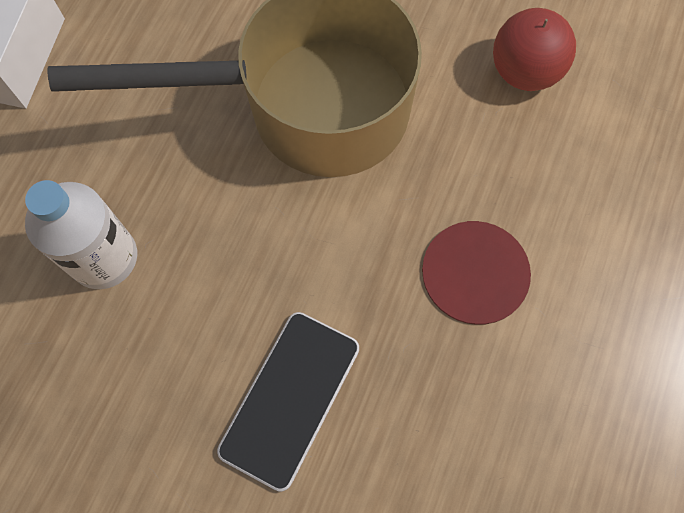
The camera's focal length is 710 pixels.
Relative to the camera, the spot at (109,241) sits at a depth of 61.8 cm.
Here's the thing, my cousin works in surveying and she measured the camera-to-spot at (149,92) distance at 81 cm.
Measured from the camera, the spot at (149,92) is 81 cm away.
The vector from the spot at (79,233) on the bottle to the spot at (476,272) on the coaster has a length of 38.8 cm.
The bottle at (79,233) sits 62.8 cm from the camera.
